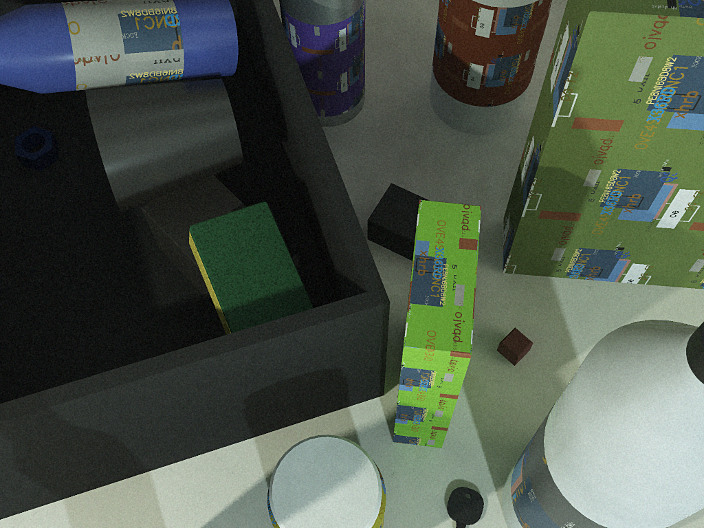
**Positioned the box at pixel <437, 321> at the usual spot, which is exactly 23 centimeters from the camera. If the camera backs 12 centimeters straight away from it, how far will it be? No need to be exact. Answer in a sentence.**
That would be 35 centimeters.

